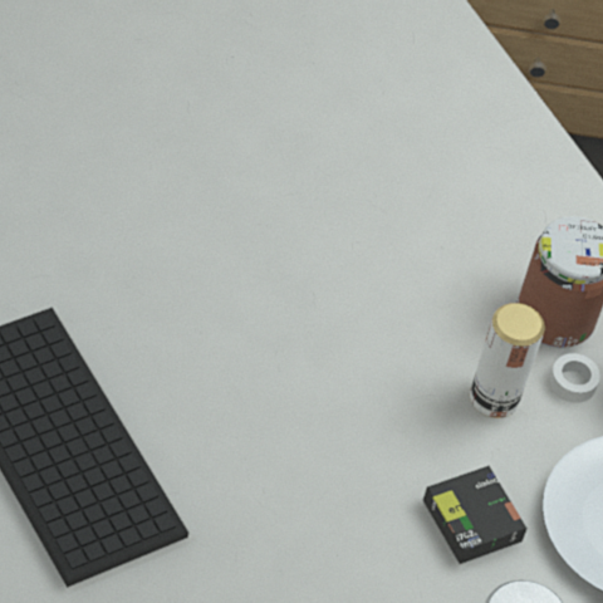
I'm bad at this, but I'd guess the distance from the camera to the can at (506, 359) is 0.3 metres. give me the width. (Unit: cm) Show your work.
Depth ~ 233.8 cm
Edge pixels: (481, 352), (531, 369)
Apparent size = sqrt((531 - 481)**2 + (369 - 352)**2) = 53 px
Focal length ~ 2320 px
Physical size = depth * apparent size / focal length = 233.8 * 53 / 2320 = 5.3 cm
